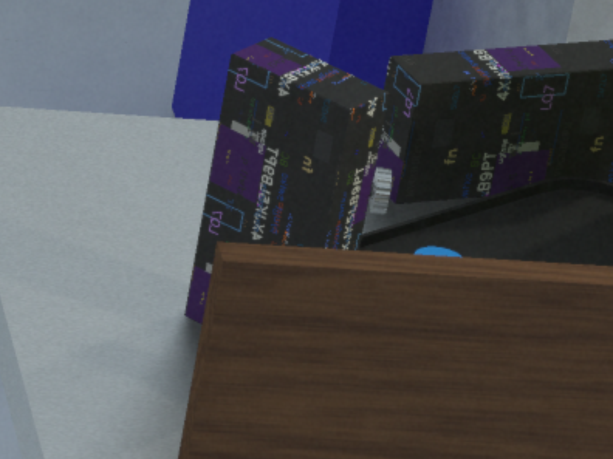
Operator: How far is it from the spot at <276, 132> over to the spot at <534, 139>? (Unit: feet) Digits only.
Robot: 1.1
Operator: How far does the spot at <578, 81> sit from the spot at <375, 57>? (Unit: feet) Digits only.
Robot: 4.6
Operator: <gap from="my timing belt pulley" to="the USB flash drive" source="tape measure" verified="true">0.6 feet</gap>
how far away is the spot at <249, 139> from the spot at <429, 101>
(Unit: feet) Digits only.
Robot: 0.8
